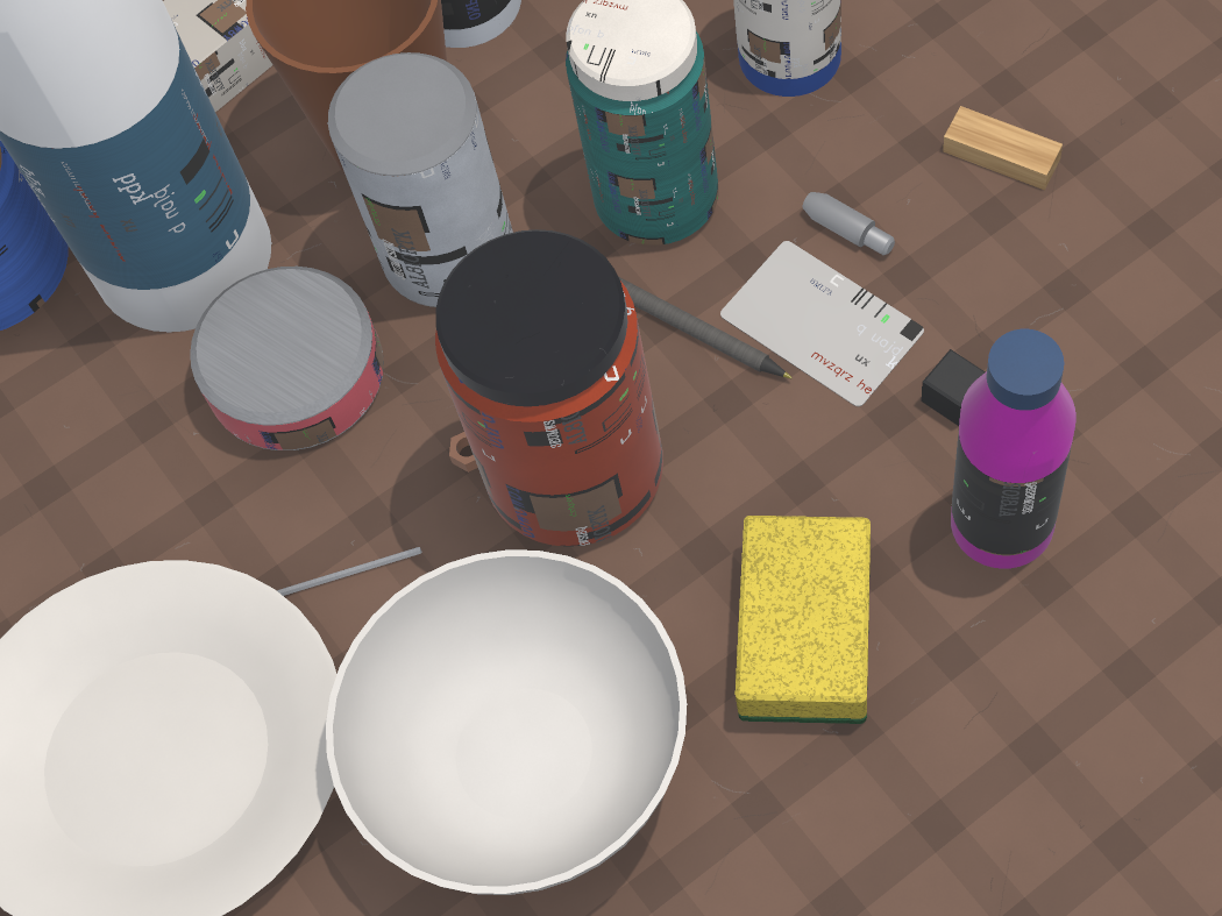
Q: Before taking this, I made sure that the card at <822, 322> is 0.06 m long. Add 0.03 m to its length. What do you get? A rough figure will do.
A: 0.09 m
